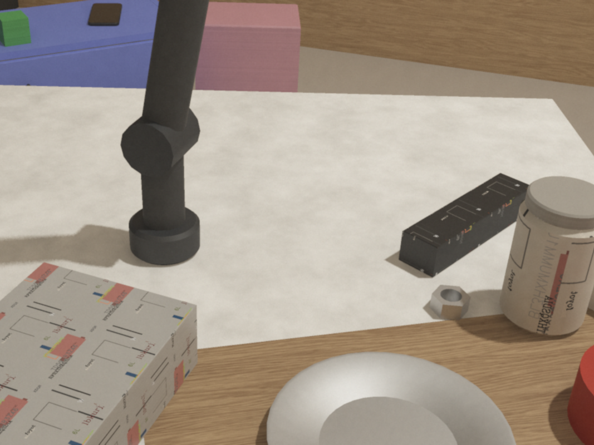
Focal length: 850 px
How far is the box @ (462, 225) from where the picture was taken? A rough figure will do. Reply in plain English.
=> Relative to the camera, the box @ (462, 225) sits at a depth of 35 in.
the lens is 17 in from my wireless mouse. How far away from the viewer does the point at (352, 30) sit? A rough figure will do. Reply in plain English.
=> The z-distance from the camera to the point at (352, 30) is 147 in.
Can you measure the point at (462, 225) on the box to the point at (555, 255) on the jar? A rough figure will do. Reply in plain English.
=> From the point at (462, 225) on the box to the point at (555, 255) on the jar it is 6 in.
